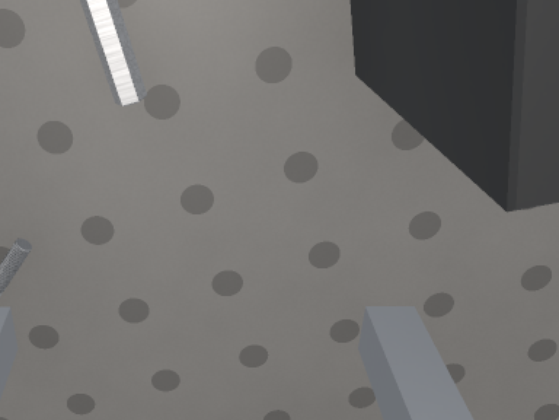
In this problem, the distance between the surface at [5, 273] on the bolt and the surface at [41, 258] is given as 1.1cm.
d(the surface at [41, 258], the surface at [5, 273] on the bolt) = 1.1cm.
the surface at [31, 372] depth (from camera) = 18.2cm.
